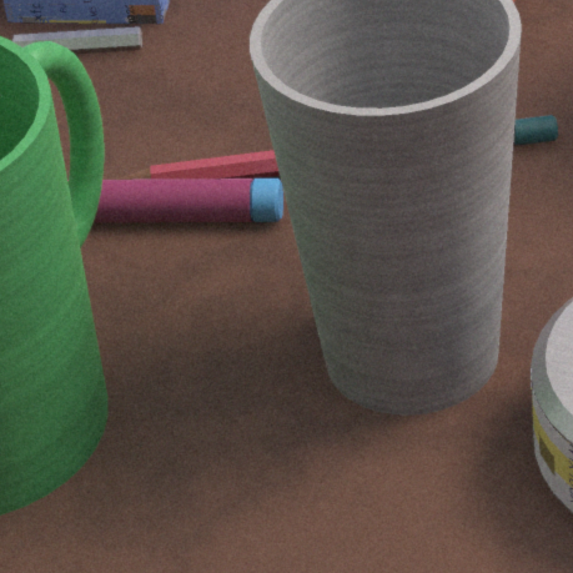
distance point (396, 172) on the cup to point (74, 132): 12.6 centimeters
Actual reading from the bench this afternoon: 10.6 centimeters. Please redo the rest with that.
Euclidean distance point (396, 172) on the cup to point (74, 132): 10.6 centimeters
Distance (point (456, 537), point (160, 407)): 8.5 centimeters
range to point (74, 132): 62.8 centimeters
